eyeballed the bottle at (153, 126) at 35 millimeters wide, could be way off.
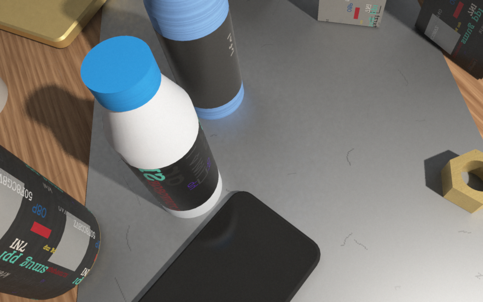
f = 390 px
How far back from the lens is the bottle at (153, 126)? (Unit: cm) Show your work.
Real size ≈ 4.4 cm
Endpoints: (118, 155), (189, 97)
Apparent size = √((189 − 118)² + (155 − 97)²) = 92 px
Depth = focal length × real size ÷ apparent size = 390 × 4.4 ÷ 92 = 18.7 cm
